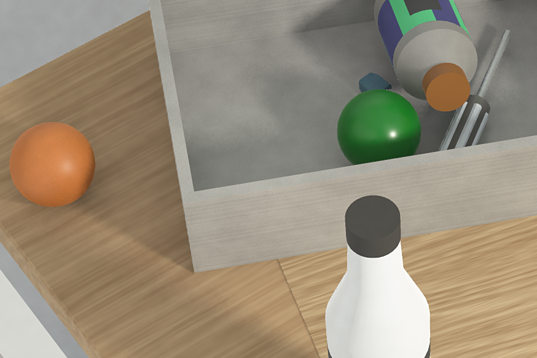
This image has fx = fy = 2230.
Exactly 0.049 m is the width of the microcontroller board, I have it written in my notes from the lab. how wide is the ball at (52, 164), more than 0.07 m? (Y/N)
N
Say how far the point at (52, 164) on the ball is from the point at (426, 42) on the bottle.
Just about 0.26 m.
